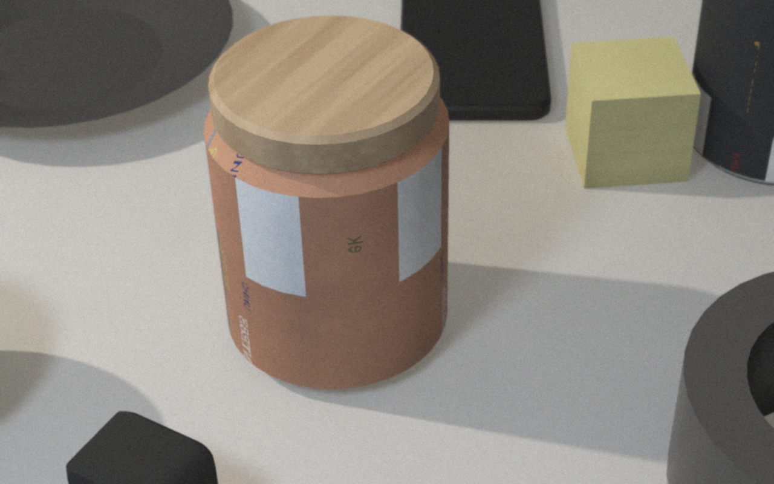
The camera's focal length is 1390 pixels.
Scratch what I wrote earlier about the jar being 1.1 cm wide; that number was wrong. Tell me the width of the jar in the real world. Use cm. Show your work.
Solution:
Depth ≈ 46.6 cm
Edges: (215, 216), (448, 187)
Size in pixels = √((448 - 215)² + (216 - 187)²) = 235 px
Actual size = depth · size in pixels / focal length = 46.6 · 235 / 1390 = 7.9 cm
